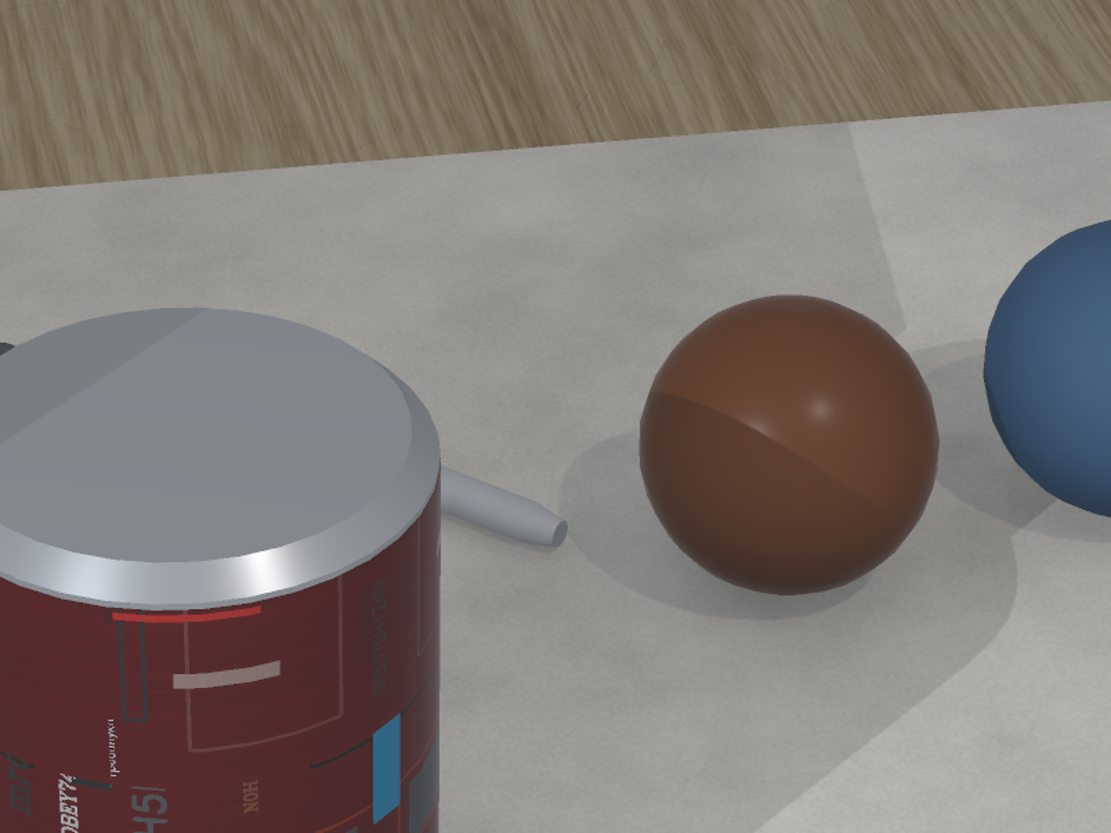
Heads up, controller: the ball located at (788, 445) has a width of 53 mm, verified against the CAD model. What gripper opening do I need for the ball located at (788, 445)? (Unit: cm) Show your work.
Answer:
Actual size ≈ 5.3 cm, as given
No estimate is needed, so the answer is 5.3 cm.
